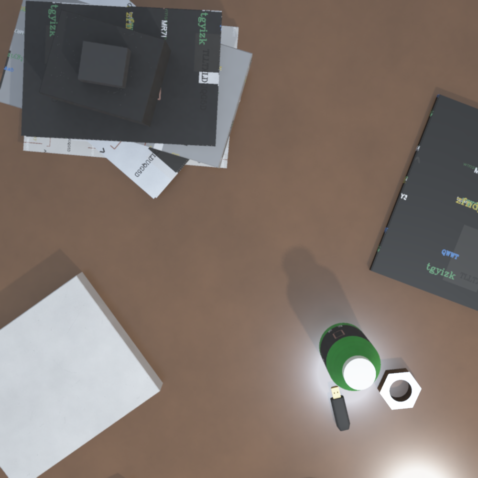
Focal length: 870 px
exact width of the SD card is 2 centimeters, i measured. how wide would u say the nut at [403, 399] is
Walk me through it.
Depth ≈ 93.2 cm
Edge pixels: (384, 399), (413, 378)
Size in the image = √((413 − 384)² + (399 − 378)²) = 36 px
Real size = depth × size in the image ÷ focal length = 93.2 × 36 ÷ 870 = 3.9 cm
